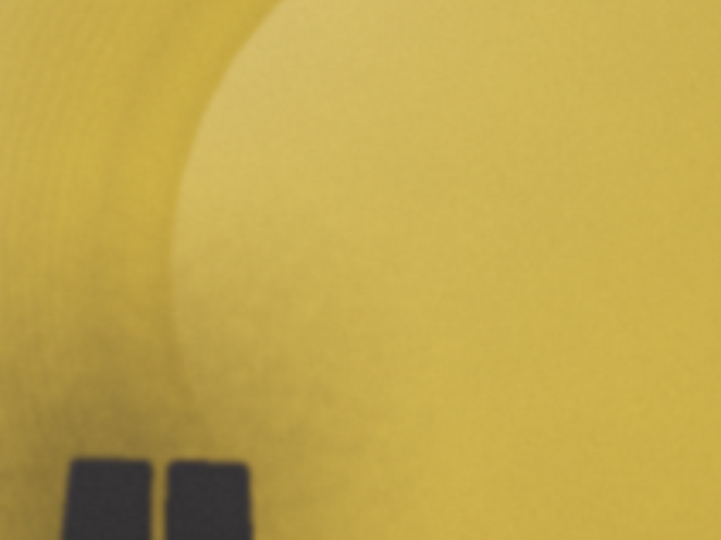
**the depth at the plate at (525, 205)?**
19 cm

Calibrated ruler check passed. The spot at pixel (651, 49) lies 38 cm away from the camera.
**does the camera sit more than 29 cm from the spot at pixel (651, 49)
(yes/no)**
yes

